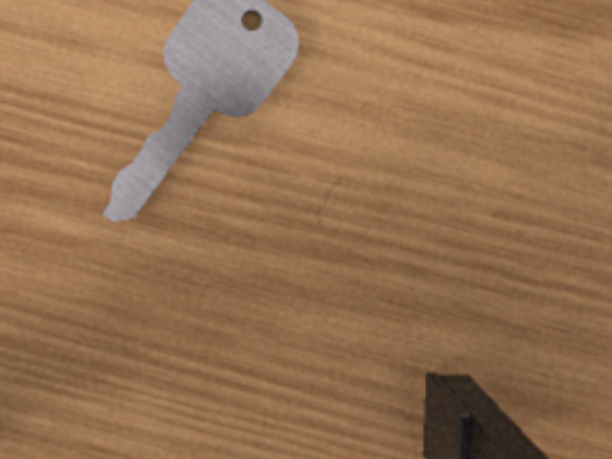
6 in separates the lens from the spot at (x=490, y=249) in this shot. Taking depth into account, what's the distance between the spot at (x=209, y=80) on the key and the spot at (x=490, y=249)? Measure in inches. 3 in
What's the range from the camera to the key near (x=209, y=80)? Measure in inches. 5 in
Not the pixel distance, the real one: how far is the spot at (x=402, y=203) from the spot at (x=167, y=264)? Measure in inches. 2 in
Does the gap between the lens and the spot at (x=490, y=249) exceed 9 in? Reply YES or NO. NO
